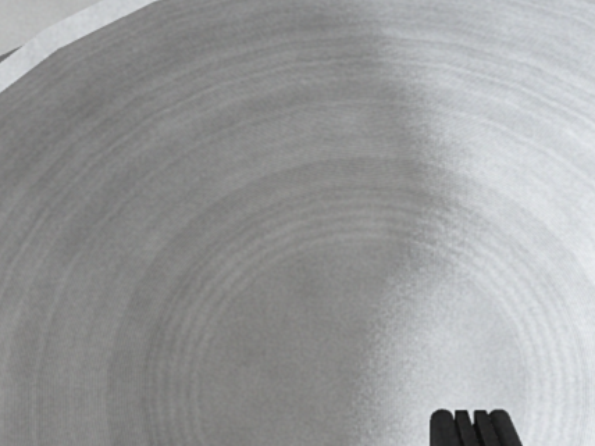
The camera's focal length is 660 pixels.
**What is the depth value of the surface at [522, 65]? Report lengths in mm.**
Looks like 103 mm.

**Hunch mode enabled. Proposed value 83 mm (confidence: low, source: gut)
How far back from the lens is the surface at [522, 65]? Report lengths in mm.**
The depth is 103 mm.

